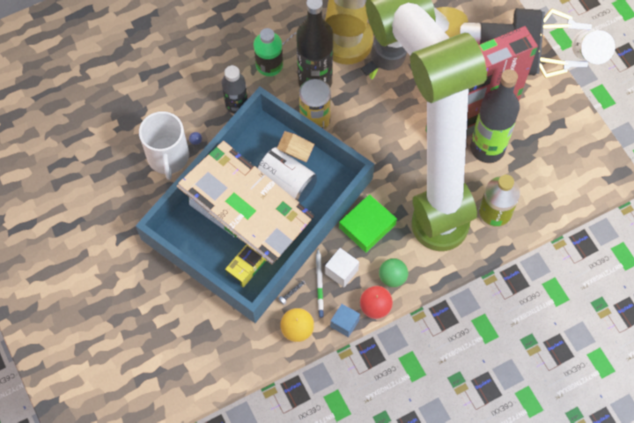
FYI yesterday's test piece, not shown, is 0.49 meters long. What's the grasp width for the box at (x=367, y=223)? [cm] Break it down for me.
Distance from the camera ≈ 228.0 cm
Endpoints: (351, 239), (383, 207)
Span in pixels = √((383 − 351)² + (239 − 207)²) = 45 px
Focal length ≈ 1120 px
Actual span = distance from the camera × span in pixels / focal length = 228.0 × 45 / 1120 = 9.2 cm
